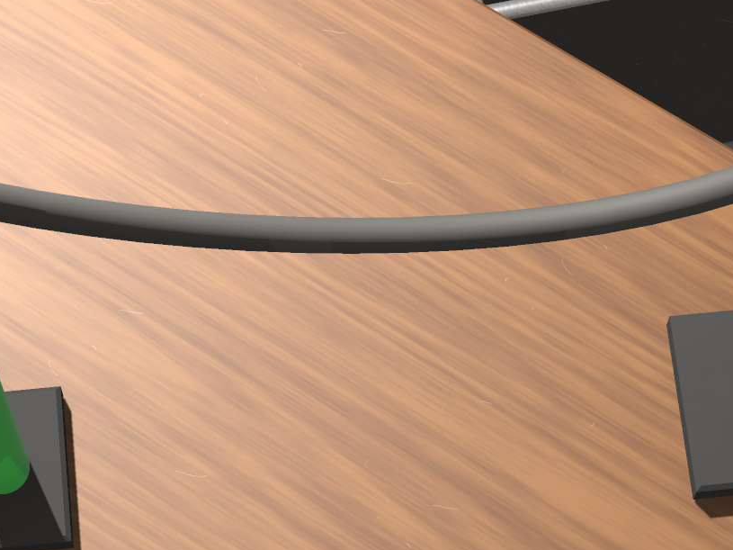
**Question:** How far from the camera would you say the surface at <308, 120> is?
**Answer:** Approx. 1164 millimeters.

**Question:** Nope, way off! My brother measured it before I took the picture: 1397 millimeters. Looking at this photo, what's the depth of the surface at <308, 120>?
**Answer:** 1397 millimeters.

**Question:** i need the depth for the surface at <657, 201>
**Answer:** Approx. 1066 millimeters.

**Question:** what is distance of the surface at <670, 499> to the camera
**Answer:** Approx. 1326 millimeters.

